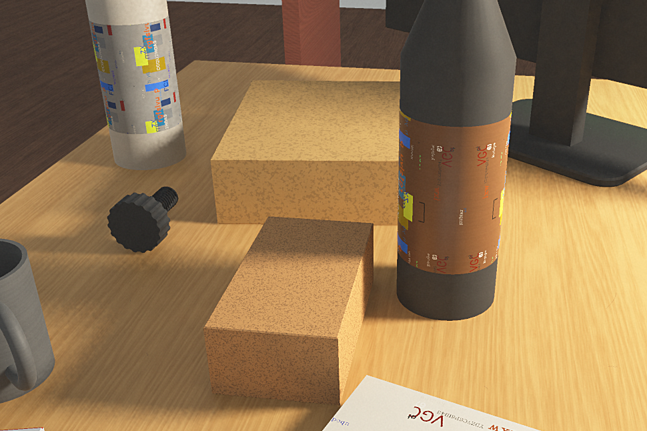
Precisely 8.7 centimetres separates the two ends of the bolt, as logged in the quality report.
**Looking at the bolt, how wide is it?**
Roughly 5.7 centimetres.

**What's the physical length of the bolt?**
8.7 centimetres.

